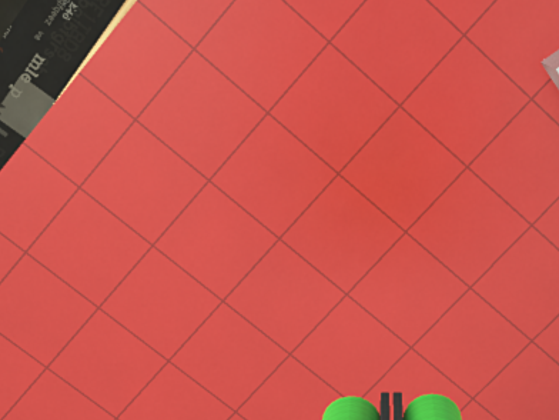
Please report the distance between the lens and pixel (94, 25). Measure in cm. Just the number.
113.7
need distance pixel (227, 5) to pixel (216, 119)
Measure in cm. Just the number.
3.2
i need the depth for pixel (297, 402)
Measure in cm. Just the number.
25.4
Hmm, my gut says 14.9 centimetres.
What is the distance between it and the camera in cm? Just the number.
25.4
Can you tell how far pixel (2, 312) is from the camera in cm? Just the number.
25.7
